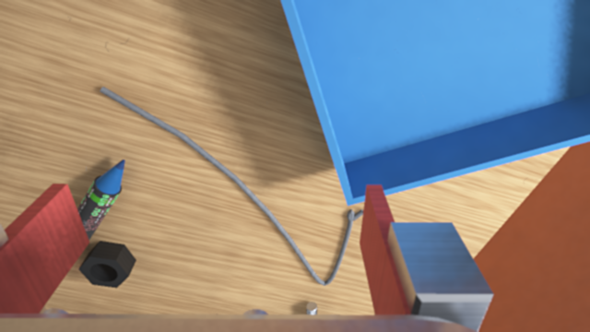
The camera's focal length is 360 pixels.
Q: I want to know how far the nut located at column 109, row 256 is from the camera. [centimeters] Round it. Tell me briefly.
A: Roughly 27 cm.
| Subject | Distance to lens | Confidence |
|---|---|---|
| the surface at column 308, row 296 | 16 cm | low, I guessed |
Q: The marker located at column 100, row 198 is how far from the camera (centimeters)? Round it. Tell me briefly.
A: Its depth is about 24 cm.
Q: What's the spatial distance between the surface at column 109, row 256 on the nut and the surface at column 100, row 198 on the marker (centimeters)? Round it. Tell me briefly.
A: It comes to 6 cm.
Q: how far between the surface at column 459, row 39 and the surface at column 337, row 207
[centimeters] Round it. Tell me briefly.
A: That's roughly 14 cm.
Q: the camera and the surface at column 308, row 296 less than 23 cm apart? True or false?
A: false
